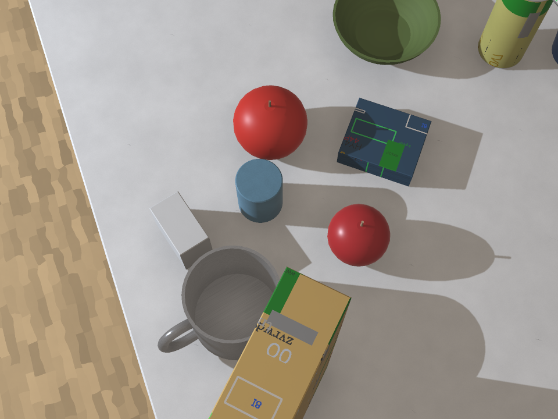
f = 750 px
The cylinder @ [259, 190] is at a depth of 75.1 centimetres.
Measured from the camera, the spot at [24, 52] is 169.9 centimetres away.
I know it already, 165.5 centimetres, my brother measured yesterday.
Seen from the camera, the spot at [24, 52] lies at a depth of 165.5 centimetres.
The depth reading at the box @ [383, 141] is 78.6 centimetres.
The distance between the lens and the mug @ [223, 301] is 74.9 centimetres.
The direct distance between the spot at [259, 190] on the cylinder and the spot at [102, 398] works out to 81.4 centimetres.
